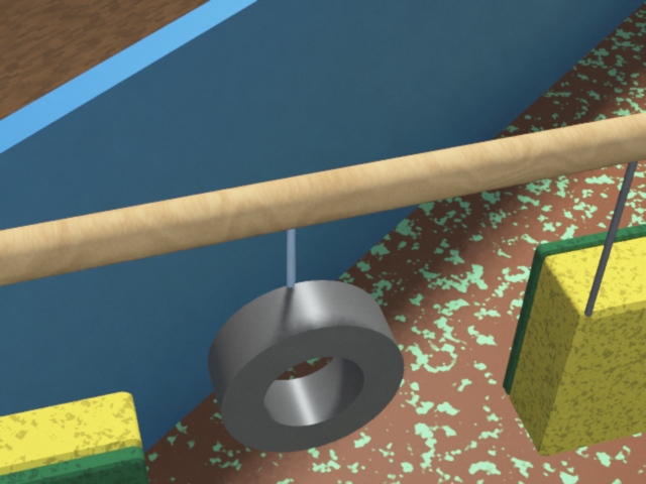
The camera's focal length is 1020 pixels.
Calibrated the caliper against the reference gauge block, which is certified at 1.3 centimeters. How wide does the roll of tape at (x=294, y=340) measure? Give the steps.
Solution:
Depth ≈ 30.5 cm
Edges: (215, 395), (393, 336)
Size in the image = sqrt((393 - 215)^2 + (395 - 336)^2) = 188 px
Real size = depth * size in the image / focal length = 30.5 * 188 / 1020 = 5.6 cm
